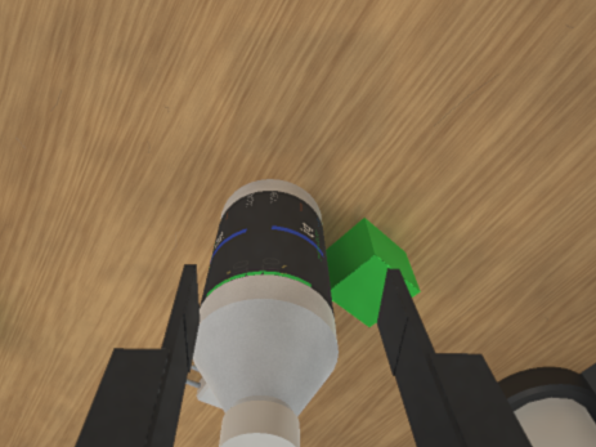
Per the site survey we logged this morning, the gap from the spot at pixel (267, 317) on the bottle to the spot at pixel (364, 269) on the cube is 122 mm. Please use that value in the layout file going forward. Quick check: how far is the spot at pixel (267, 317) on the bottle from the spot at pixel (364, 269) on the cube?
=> 122 mm
